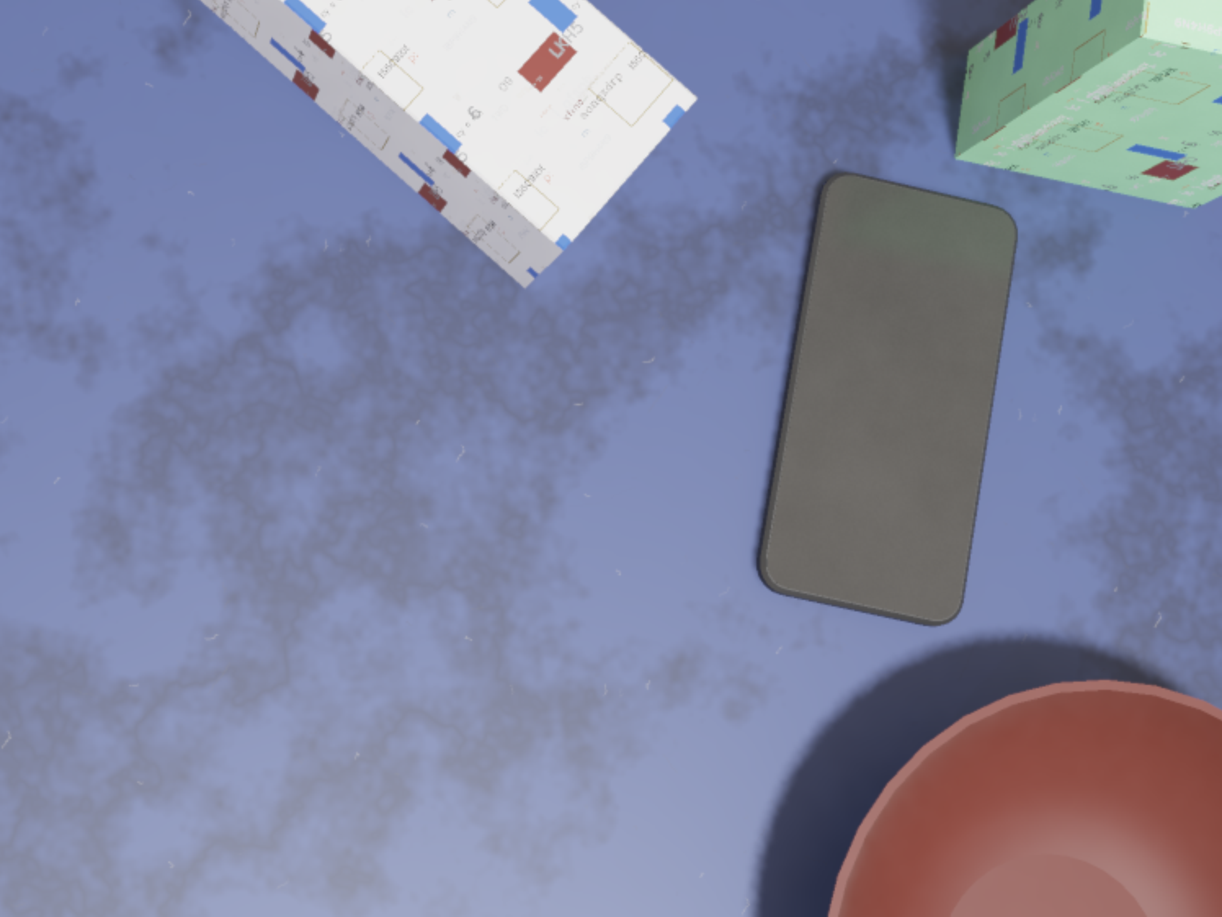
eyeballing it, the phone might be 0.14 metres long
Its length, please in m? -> 0.146 metres.
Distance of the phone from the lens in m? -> 0.916 metres.
